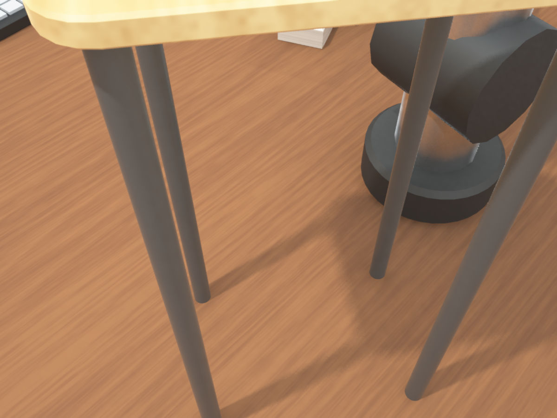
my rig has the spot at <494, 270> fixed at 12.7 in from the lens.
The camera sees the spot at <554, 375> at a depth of 11.2 in.
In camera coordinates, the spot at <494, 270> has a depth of 12.7 in.
